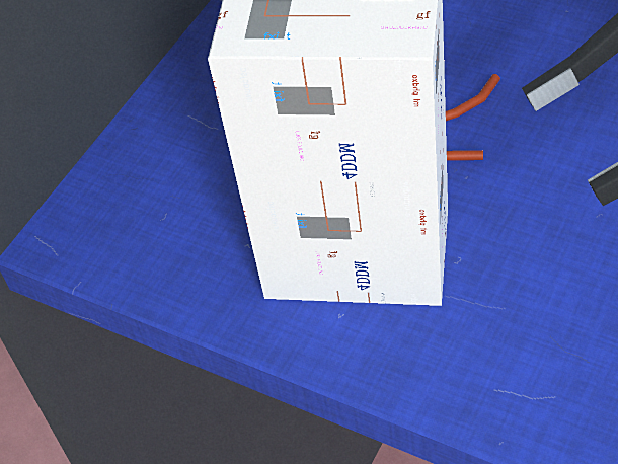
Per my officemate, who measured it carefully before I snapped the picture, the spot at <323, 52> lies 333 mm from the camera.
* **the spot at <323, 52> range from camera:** 333 mm
